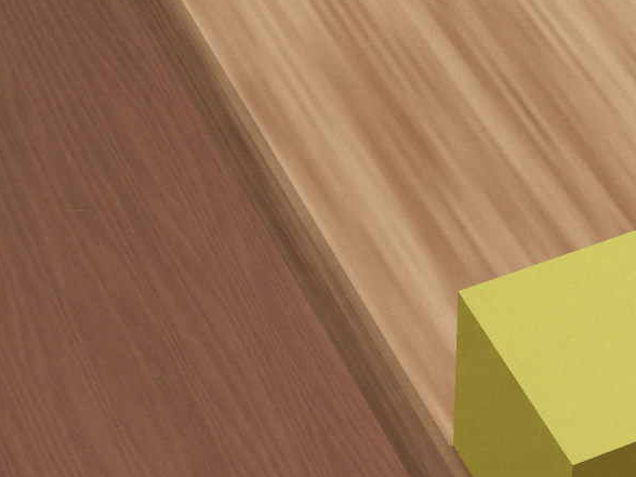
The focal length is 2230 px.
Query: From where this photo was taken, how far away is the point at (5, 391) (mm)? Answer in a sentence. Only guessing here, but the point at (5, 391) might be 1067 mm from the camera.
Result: The depth of the point at (5, 391) is 1638 mm.
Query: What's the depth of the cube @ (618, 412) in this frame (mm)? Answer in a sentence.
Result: The range from the camera to the cube @ (618, 412) is 413 mm.
